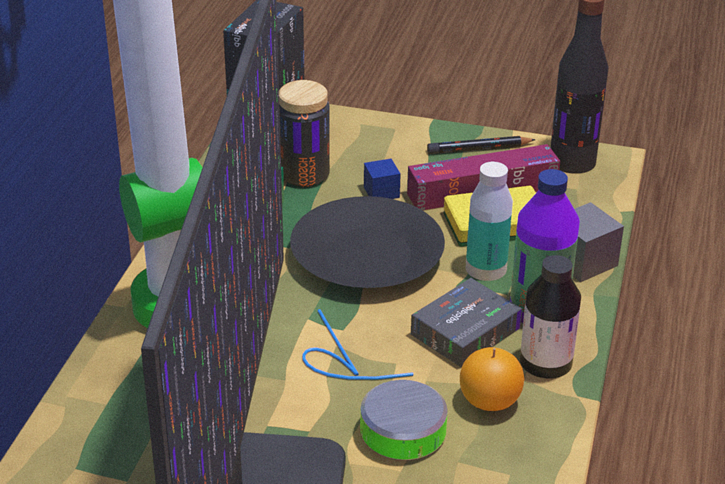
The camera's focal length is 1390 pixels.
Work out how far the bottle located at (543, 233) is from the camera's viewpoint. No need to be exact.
144 centimeters

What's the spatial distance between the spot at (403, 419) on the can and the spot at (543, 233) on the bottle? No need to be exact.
25 centimeters

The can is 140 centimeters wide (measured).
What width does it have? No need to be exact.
140 centimeters can't be right. It looks like about 8 centimeters.

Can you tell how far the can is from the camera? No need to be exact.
134 centimeters

